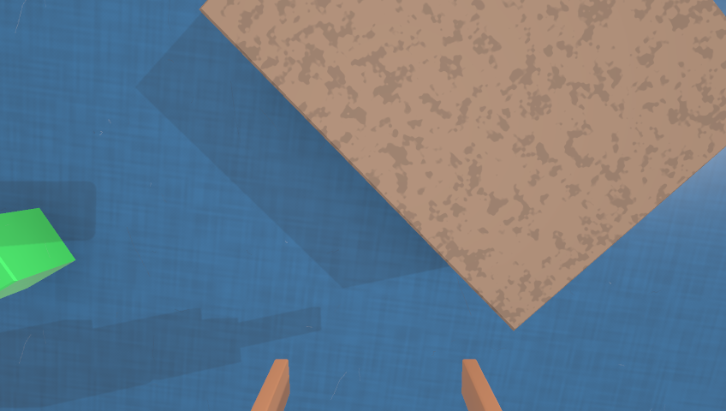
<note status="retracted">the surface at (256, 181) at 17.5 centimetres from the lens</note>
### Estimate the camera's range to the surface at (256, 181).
18.6 centimetres.

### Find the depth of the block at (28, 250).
17.1 centimetres.

